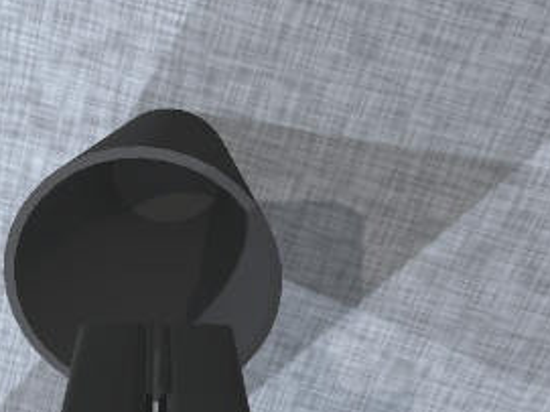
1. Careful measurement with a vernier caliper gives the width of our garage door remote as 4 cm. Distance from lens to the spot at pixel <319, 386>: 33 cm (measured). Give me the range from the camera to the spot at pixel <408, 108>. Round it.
29 cm
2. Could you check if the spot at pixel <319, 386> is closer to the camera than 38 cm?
yes
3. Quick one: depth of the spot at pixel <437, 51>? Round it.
28 cm
